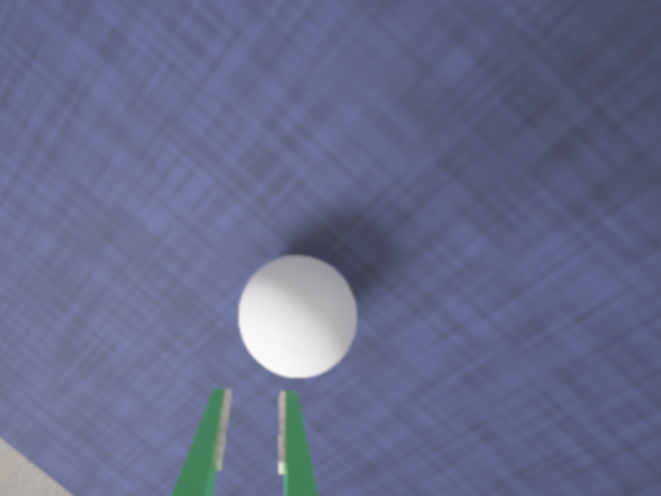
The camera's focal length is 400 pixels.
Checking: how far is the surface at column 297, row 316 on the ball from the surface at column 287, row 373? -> Approximately 2.2 cm.
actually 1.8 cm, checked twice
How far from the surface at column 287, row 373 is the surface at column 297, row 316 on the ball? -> Using the given value, 1.8 cm.
